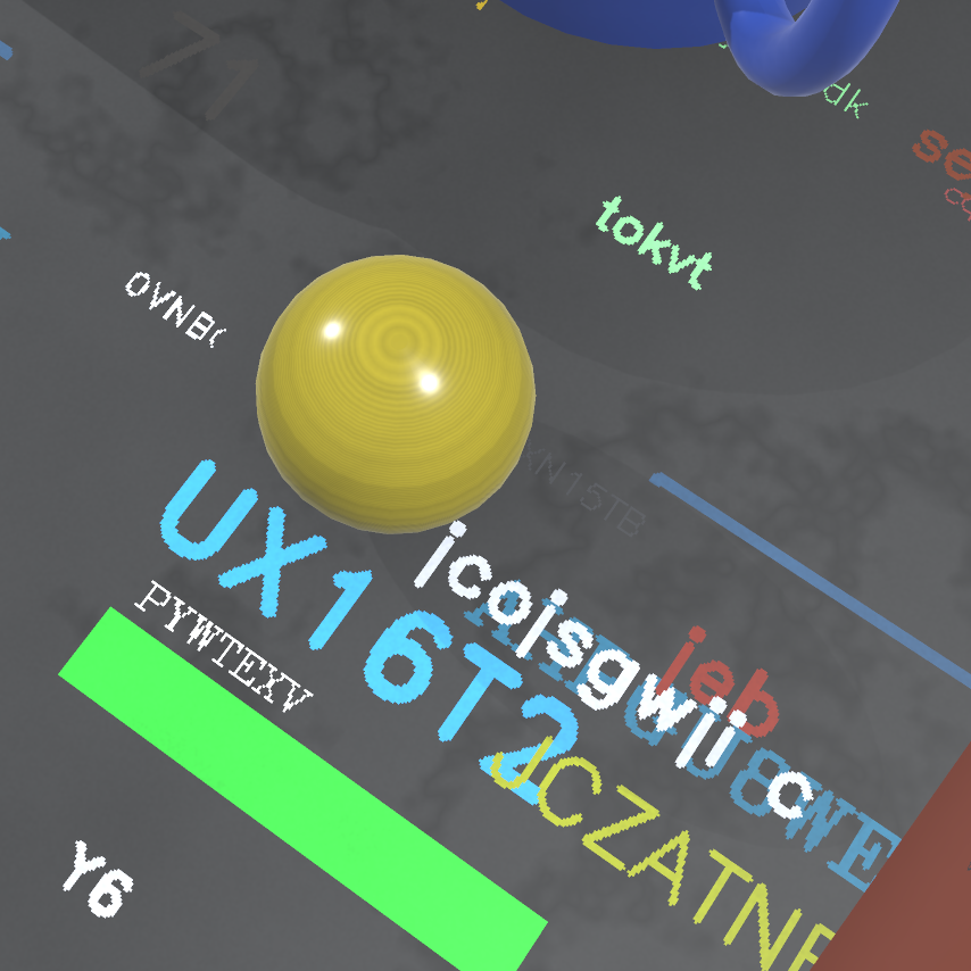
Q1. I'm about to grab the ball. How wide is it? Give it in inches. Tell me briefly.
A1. 1.5 inches or so.

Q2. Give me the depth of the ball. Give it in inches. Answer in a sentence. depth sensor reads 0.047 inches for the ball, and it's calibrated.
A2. It looks closer to 8 inches, so I'd double-check that 0.047 inches.

